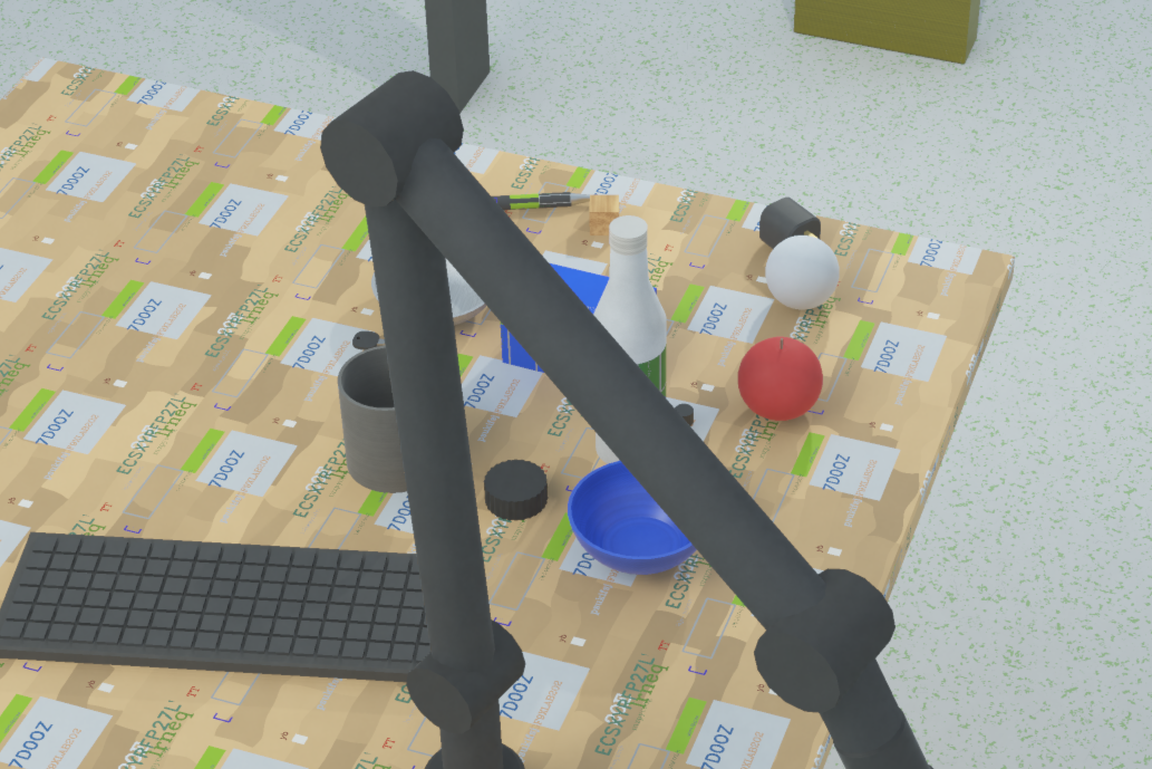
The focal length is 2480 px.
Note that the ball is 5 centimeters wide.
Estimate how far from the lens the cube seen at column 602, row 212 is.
approximately 179 centimeters
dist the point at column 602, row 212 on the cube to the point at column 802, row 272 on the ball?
approximately 17 centimeters
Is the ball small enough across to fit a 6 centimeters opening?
yes
